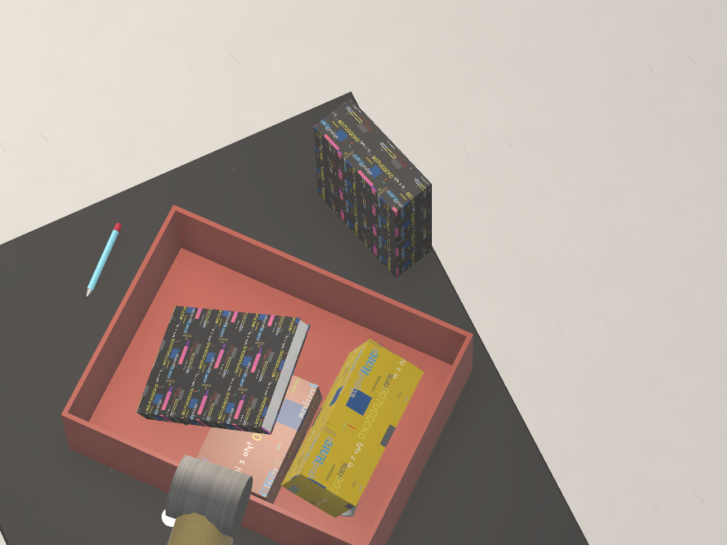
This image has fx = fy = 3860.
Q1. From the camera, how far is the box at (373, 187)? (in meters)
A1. 4.58 metres

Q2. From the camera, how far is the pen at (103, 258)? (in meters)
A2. 4.77 metres

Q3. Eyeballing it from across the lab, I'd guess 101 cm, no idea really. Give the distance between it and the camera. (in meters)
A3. 4.77 metres

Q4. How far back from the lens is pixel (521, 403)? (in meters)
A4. 5.69 metres

